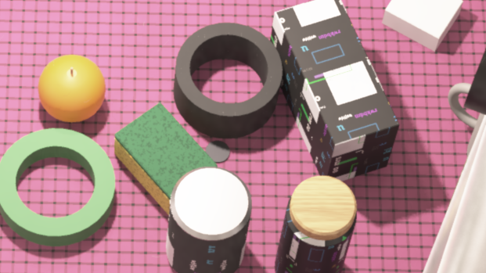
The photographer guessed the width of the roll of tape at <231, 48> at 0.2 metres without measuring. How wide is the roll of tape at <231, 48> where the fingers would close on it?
0.1 metres
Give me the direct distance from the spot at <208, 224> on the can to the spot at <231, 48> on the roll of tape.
0.25 metres
